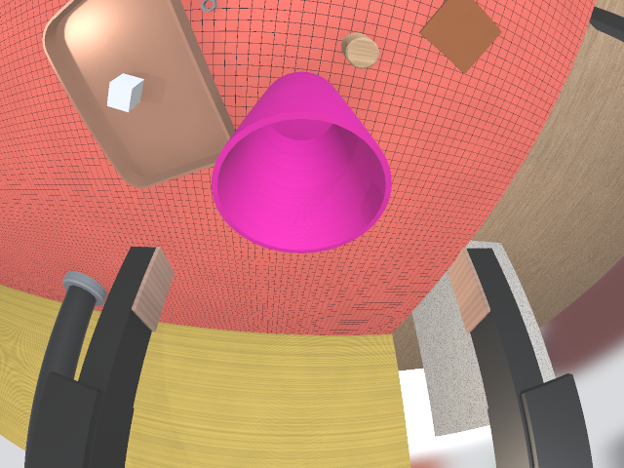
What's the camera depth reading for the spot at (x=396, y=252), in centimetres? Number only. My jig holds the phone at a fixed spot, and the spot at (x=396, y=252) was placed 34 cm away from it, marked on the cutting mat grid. 34
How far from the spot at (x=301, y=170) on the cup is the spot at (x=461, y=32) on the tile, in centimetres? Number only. 16
